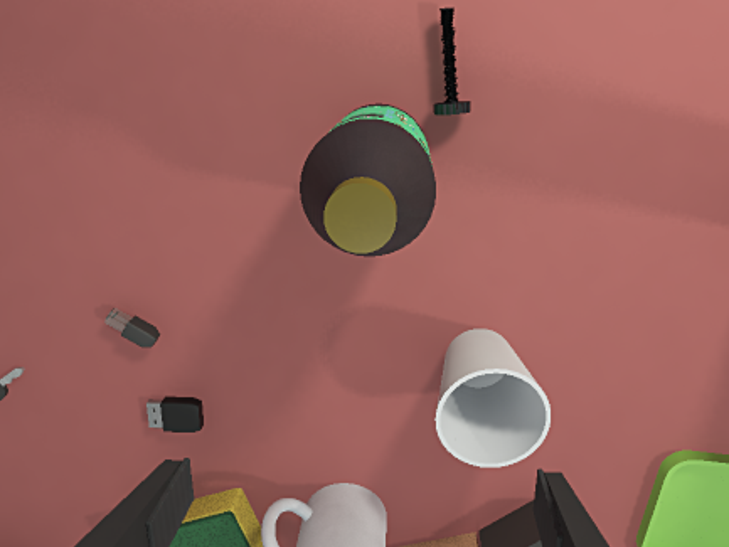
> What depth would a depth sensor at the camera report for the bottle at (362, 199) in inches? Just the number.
9.5
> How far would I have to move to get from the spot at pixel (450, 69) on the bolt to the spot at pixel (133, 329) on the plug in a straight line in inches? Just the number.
11.6
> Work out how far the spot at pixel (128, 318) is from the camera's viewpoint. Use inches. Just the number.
17.9
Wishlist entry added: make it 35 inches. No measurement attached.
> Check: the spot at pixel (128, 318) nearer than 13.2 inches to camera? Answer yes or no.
No
